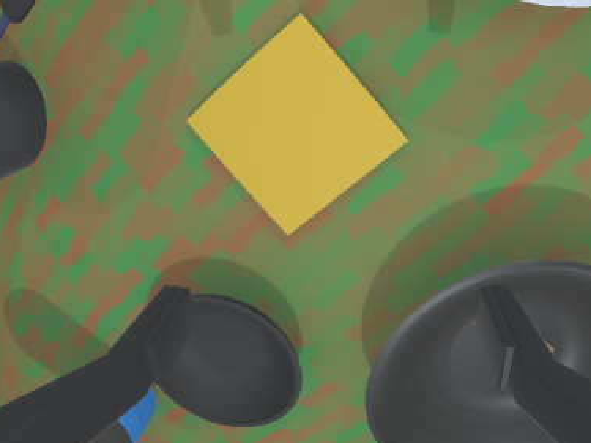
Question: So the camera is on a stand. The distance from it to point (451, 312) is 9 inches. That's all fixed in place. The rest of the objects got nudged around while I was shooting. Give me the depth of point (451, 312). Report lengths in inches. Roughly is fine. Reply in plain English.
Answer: Point (451, 312) has a depth from the camera of 9 inches.

